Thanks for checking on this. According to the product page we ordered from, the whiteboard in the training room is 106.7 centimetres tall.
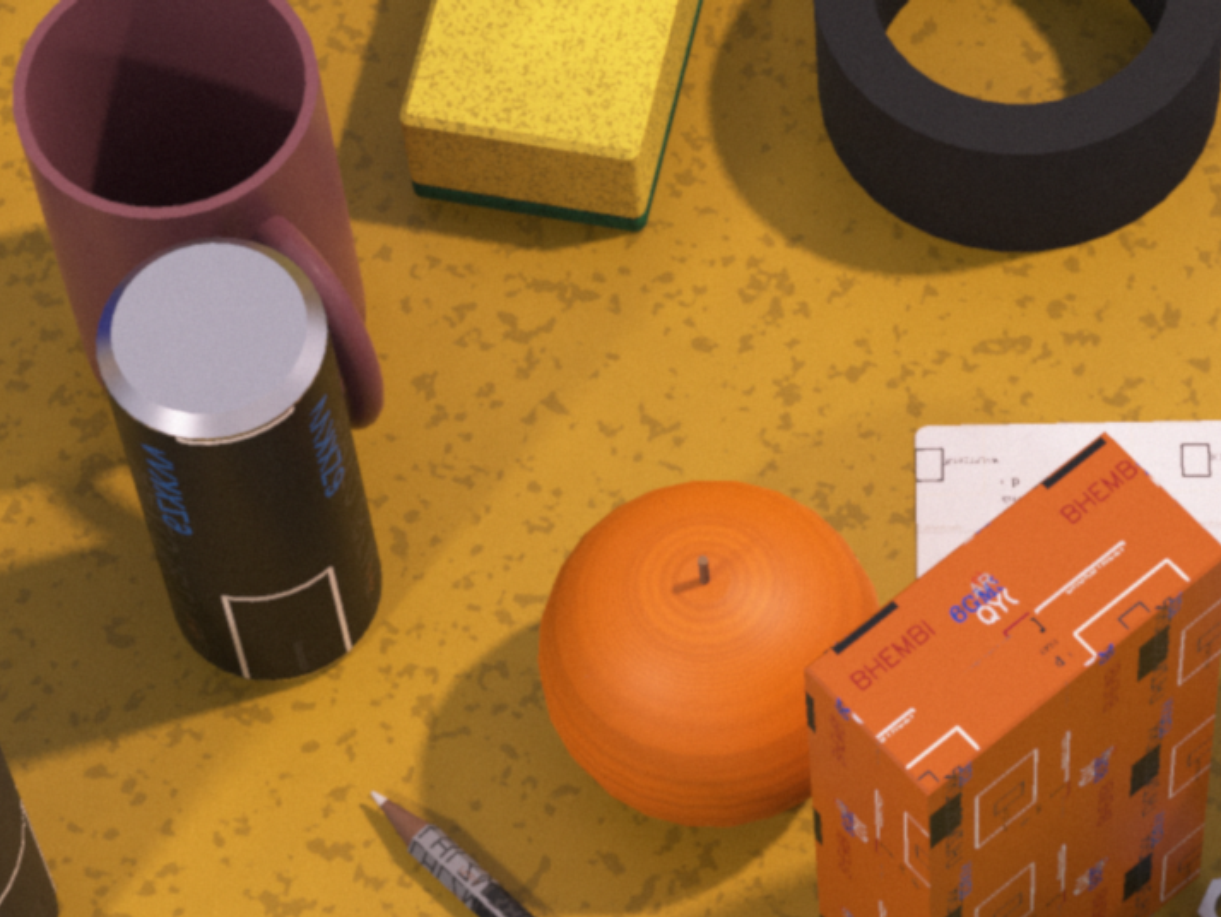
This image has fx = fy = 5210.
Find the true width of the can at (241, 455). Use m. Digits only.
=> 0.052
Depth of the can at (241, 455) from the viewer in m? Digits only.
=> 1.189
